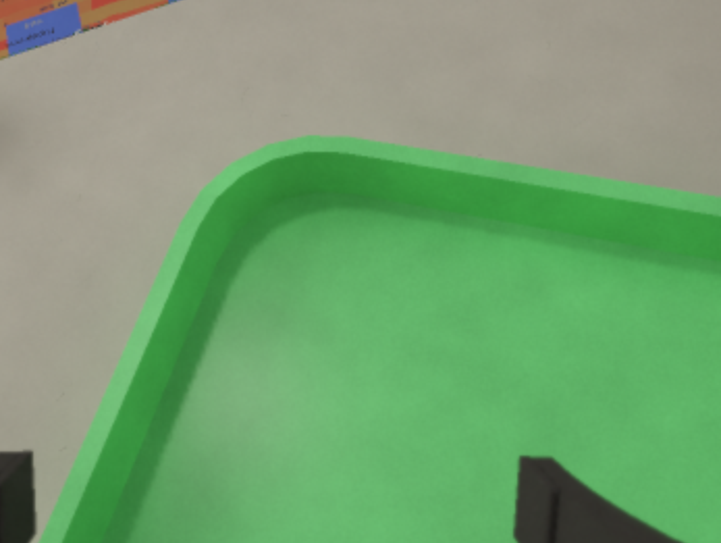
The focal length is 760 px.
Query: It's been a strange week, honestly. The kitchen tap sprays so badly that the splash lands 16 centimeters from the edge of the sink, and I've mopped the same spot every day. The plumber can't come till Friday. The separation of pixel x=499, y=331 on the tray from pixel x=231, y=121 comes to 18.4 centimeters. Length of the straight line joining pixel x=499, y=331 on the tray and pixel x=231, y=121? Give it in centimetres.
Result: 18.4
